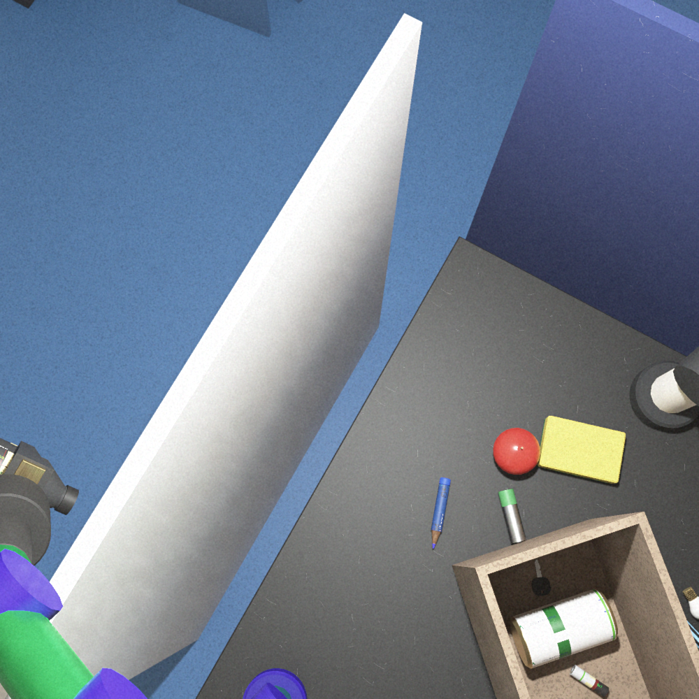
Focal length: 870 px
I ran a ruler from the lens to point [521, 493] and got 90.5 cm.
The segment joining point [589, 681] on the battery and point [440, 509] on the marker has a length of 21.8 cm.
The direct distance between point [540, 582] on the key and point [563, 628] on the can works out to 6.2 cm.
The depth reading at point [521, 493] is 90.5 cm.
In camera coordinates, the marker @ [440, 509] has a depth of 89 cm.
